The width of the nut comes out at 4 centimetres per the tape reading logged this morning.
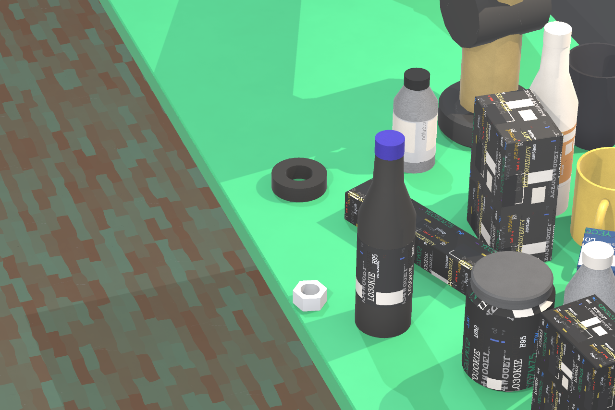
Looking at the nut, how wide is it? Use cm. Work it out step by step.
Actual span ≈ 4.0 cm (as stated)
There's nothing to calculate: the width is 4.0 cm.
